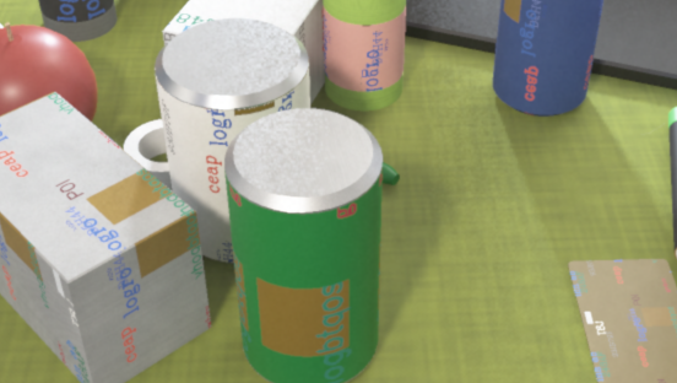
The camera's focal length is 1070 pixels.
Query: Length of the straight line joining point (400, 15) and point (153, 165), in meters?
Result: approximately 0.168 m
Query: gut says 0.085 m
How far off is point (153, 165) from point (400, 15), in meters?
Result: approximately 0.168 m
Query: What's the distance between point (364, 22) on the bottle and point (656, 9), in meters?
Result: approximately 0.233 m
